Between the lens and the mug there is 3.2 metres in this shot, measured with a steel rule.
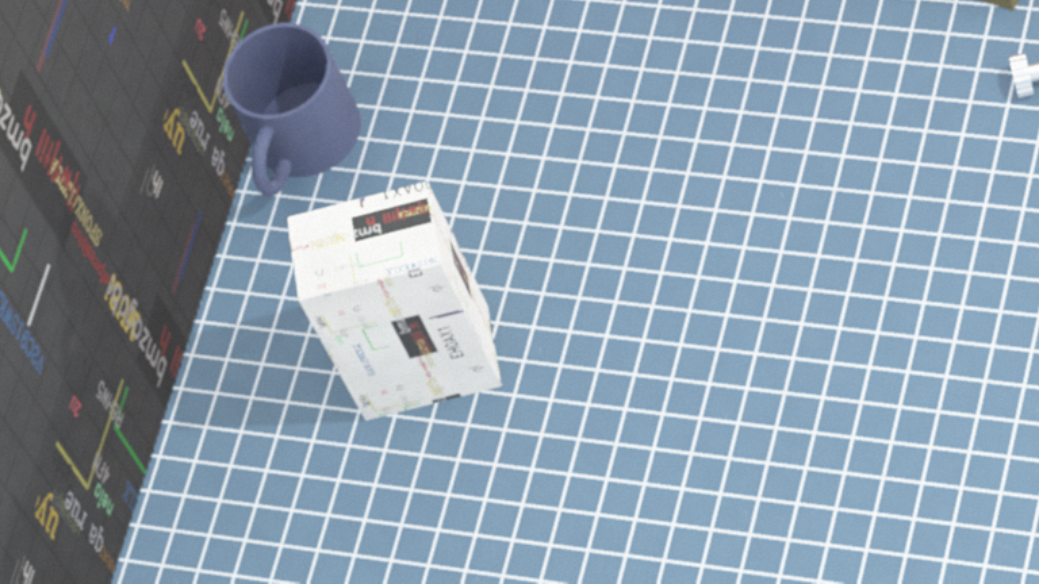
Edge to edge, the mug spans 0.08 metres.
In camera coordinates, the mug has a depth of 3.2 metres.
